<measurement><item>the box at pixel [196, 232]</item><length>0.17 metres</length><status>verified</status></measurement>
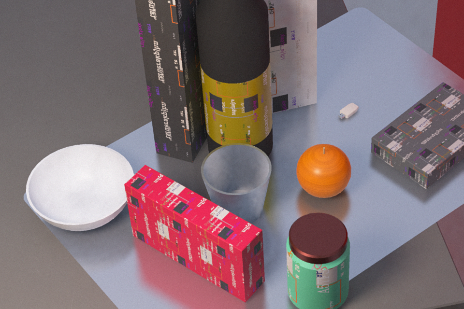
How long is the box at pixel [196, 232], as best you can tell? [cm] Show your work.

Physical span ≈ 17.0 cm (given)
Answer: 17.0 cm
